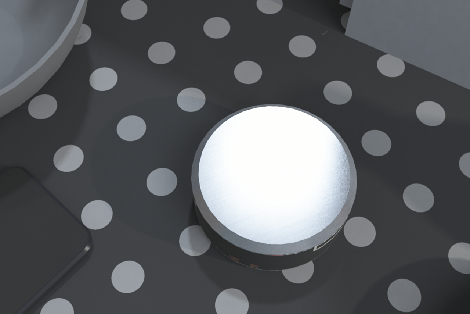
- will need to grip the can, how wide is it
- Roughly 0.083 m
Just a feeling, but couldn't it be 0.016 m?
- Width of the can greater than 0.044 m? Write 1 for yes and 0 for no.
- 1
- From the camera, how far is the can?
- Roughly 0.302 m
